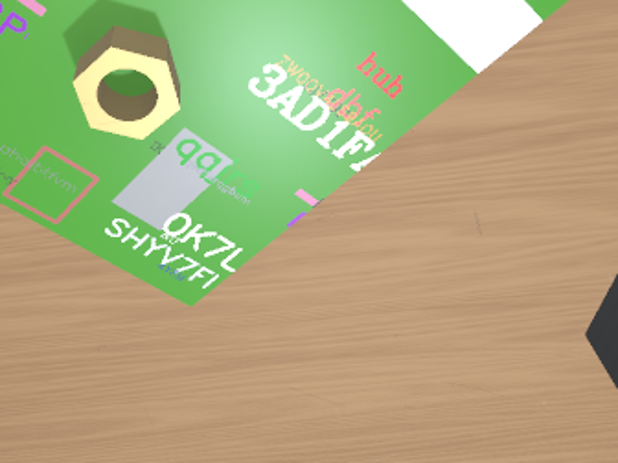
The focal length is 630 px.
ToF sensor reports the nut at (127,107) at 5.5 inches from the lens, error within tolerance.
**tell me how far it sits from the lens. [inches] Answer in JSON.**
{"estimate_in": 5.5}

